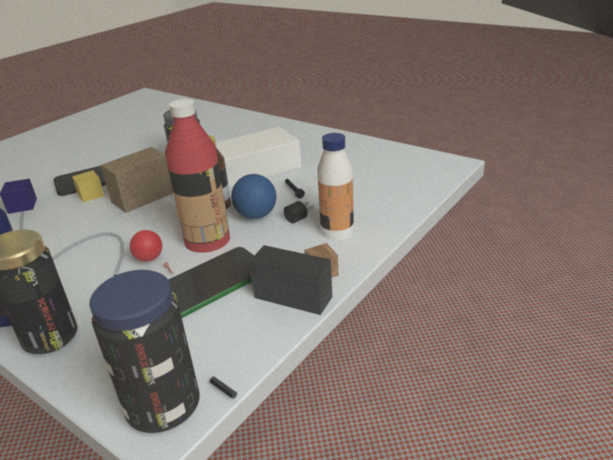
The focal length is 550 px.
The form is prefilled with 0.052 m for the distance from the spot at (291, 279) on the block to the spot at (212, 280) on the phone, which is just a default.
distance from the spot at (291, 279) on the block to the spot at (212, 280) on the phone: 0.121 m.
